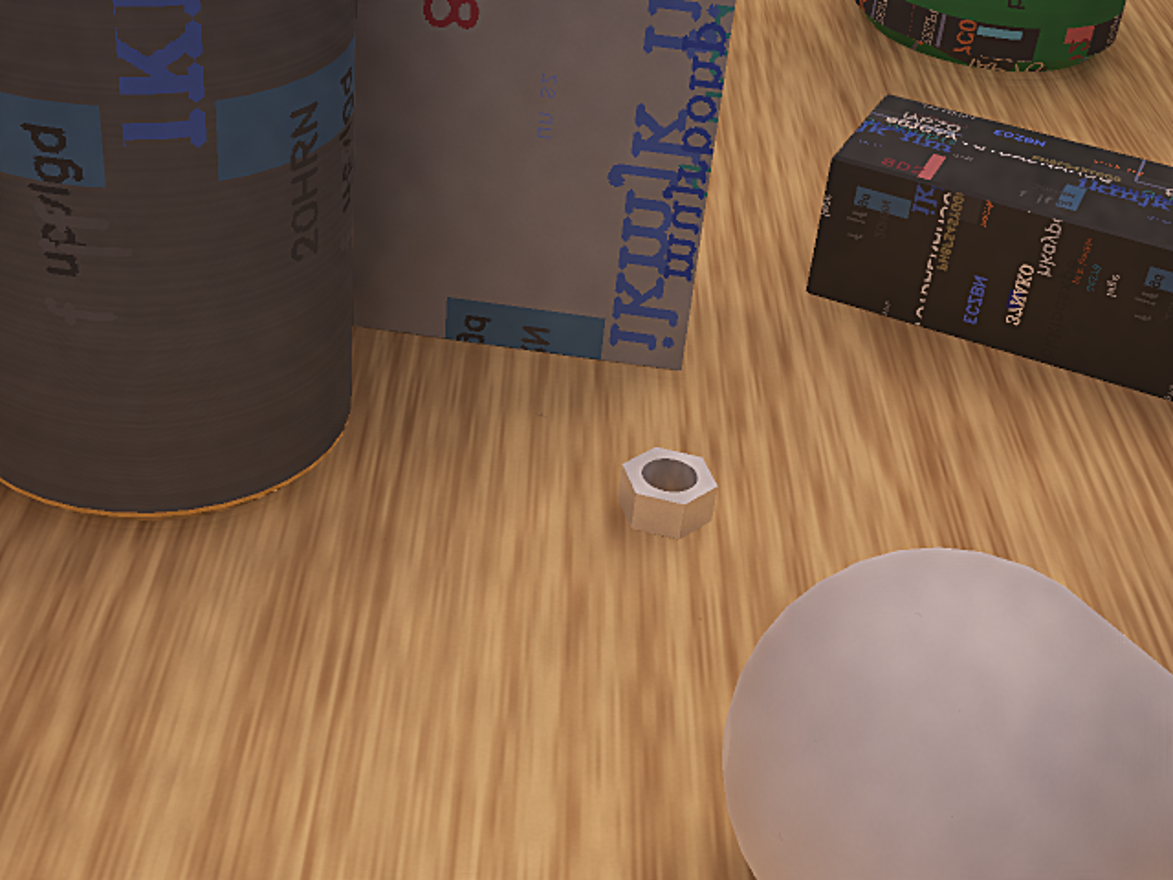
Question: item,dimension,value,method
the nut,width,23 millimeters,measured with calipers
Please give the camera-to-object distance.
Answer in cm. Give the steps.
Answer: Actual size = 2.3 cm (given)
Edge pixels: (620, 485), (714, 501)
Size in the image = √((714 − 620)² + (501 − 485)²) = 95 px
Focal length ≈ 1640 px
Depth = focal length × actual size / size in the image = 1640 × 2.3 / 95 = 39.7 cm
